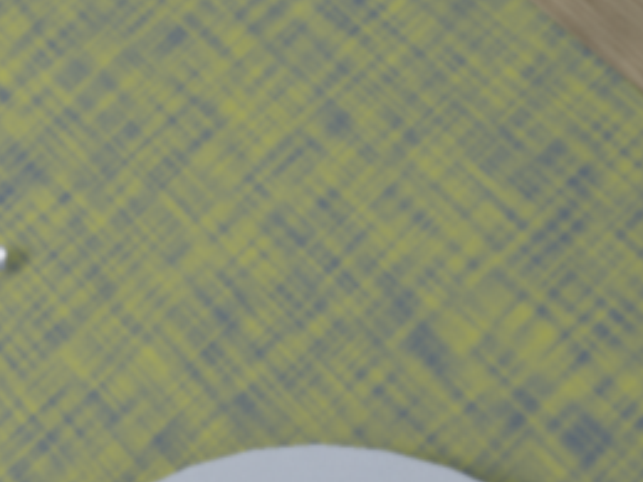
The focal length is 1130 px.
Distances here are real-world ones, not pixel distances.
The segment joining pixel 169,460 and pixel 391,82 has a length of 6 inches.
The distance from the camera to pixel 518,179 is 16 inches.
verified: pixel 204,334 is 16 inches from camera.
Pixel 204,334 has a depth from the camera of 16 inches.
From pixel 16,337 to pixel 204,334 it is 3 inches.
